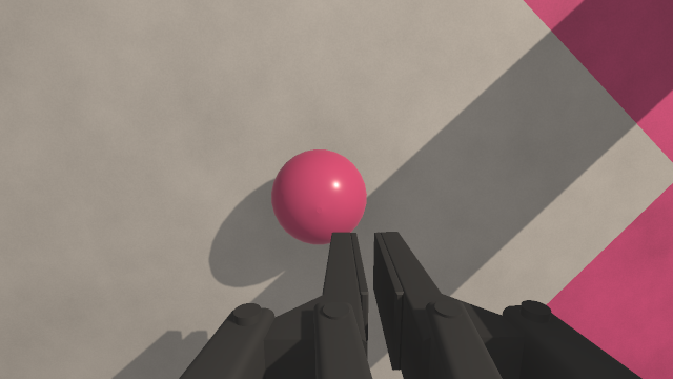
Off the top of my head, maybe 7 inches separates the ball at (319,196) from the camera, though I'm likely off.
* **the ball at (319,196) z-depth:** 5 inches
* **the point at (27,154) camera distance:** 7 inches
